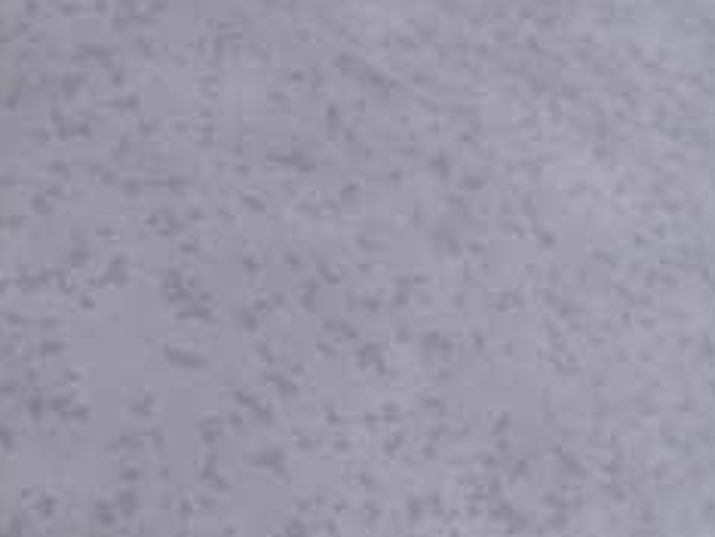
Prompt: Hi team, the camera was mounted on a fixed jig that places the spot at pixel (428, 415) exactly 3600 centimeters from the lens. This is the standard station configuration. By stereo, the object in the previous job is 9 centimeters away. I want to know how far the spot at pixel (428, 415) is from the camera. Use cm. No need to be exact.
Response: That 3600 centimeters doesn't fit this picture. I'd estimate 21 centimeters.

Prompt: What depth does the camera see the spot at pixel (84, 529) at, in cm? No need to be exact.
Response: 15 centimeters

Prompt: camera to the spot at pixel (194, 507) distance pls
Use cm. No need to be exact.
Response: 17 centimeters

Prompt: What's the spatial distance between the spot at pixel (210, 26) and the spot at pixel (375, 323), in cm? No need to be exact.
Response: 12 centimeters

